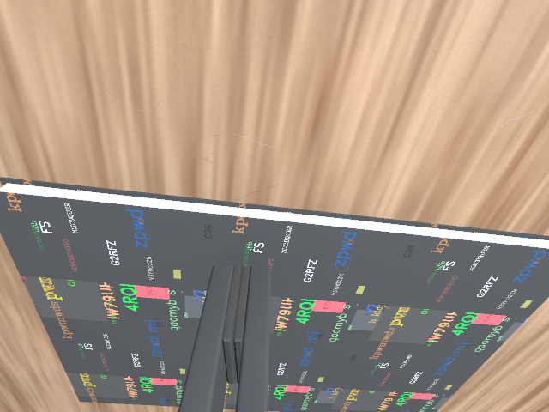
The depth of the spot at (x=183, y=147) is 99 mm.
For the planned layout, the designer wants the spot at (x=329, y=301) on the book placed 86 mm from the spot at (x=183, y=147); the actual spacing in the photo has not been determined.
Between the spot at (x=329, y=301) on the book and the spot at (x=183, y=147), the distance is 83 mm.
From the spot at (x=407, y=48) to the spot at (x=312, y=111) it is 29 mm.
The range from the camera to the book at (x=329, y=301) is 129 mm.
